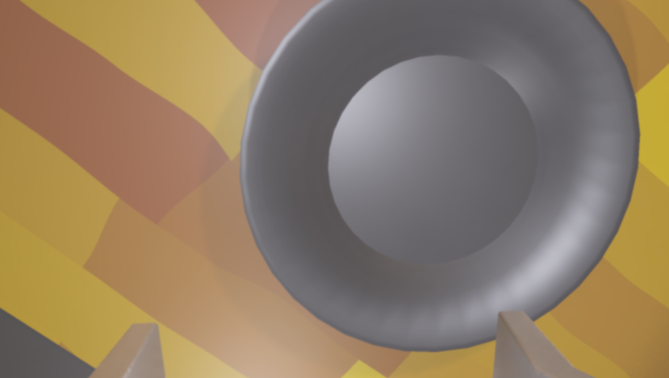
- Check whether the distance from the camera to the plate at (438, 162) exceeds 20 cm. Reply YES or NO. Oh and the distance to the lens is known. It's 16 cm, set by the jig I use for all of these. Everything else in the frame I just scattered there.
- NO
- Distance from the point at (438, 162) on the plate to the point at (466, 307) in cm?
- 5 cm
